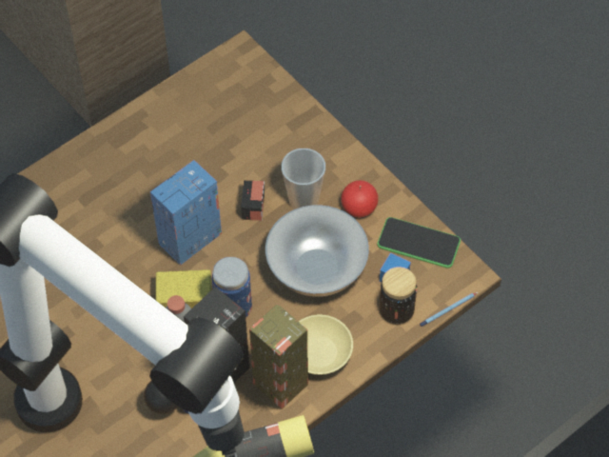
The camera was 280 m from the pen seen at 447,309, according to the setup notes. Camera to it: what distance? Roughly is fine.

Roughly 278 cm. The 280 m figure must have the wrong number or unit.

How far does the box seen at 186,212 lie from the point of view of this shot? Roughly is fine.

272 cm

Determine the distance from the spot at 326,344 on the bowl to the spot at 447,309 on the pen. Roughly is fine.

23 cm

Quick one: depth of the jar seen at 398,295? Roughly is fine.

269 cm

